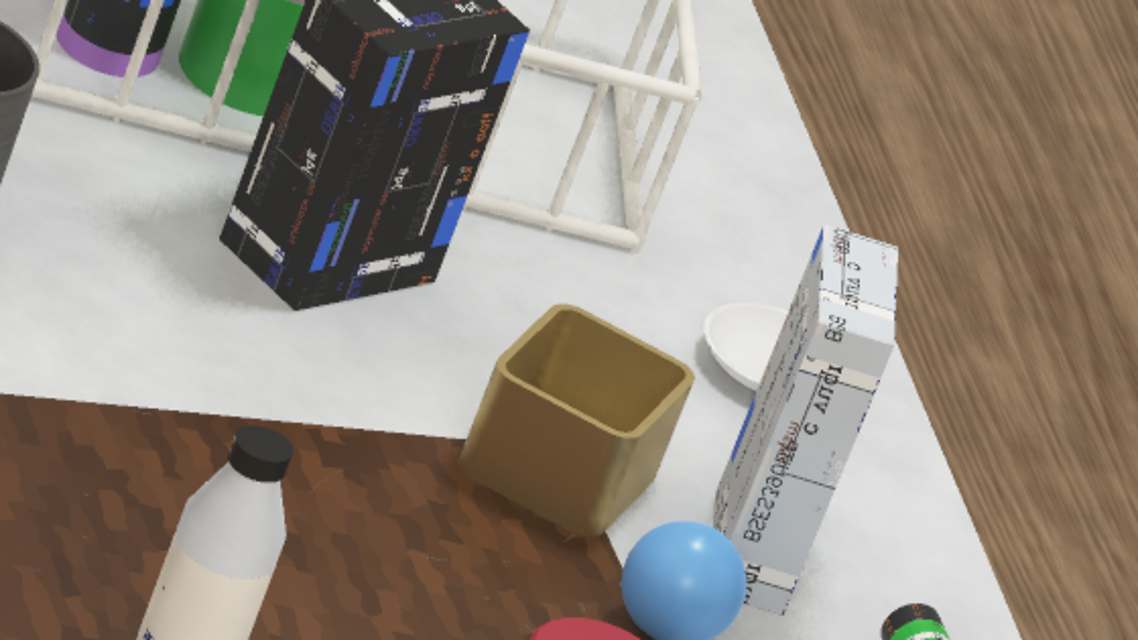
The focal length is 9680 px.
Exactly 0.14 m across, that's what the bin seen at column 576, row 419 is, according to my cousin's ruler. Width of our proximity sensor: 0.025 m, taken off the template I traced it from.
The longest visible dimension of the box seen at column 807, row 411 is 0.25 m.
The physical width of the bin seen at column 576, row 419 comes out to 0.14 m.
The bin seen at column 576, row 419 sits 6.8 m from the camera.
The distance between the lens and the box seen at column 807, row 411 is 6.75 m.
